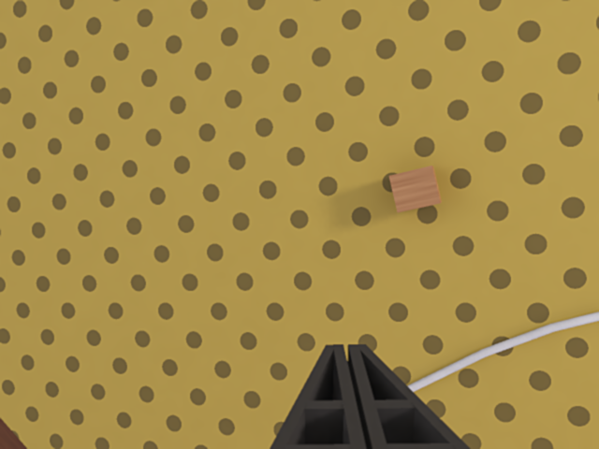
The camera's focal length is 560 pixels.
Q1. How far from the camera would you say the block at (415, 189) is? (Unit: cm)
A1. 29.2 cm

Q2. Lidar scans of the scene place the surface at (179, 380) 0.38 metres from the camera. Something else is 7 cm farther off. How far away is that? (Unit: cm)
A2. 45 cm

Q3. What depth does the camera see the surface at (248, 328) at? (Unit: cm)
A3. 36.4 cm

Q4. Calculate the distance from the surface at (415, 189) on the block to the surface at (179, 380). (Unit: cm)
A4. 20.4 cm

